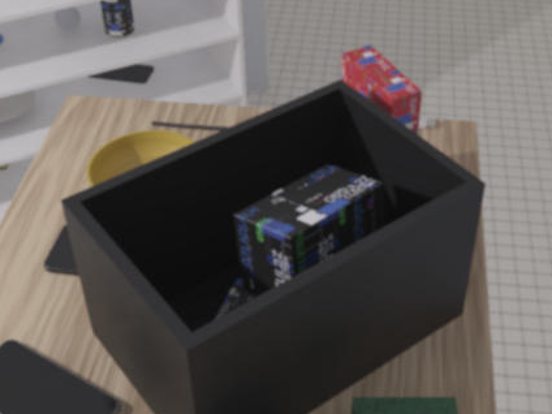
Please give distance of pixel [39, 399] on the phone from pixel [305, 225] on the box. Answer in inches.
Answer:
11.3
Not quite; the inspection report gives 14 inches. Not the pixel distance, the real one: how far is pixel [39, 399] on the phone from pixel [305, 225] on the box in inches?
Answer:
14
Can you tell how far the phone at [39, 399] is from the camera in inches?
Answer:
39.3
